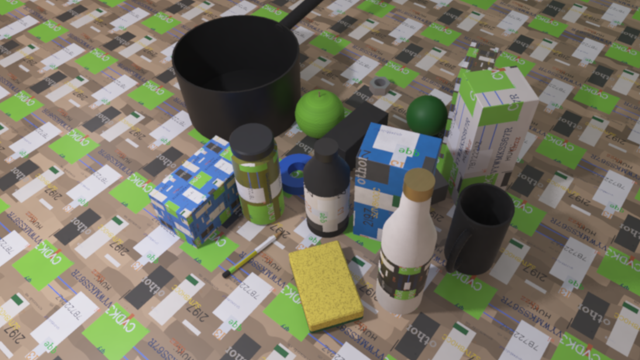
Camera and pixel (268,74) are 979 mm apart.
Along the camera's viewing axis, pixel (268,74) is 979 mm out.
